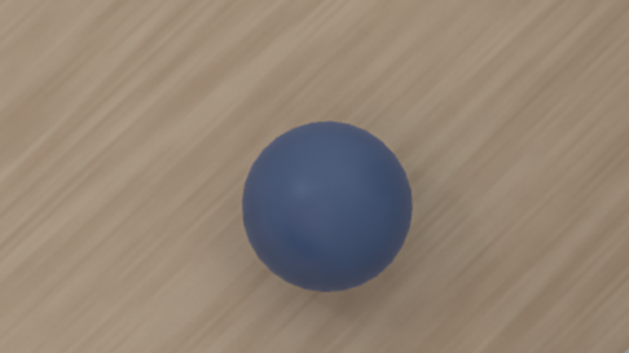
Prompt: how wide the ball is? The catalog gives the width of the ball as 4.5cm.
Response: 4.5cm.

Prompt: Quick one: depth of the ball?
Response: ~43.1cm.

